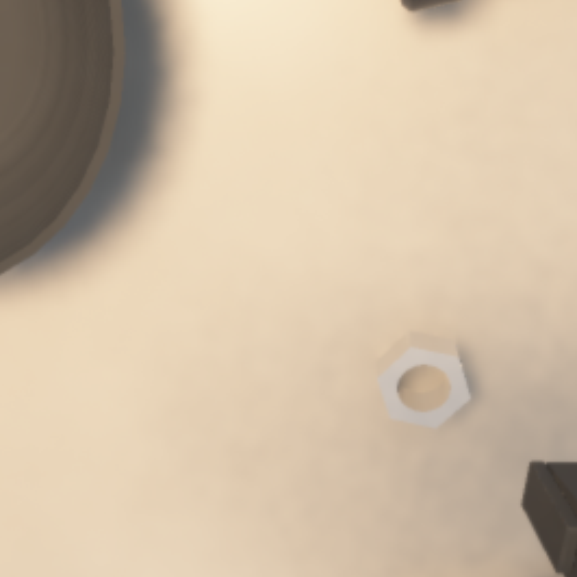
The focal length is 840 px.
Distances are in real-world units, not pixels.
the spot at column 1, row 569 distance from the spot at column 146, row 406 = 10.1 cm
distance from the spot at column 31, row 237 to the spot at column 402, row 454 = 14.3 cm
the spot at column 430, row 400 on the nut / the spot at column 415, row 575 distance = 7.6 cm
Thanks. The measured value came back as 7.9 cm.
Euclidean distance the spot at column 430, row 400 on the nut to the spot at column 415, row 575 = 7.9 cm
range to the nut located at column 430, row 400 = 28.3 cm
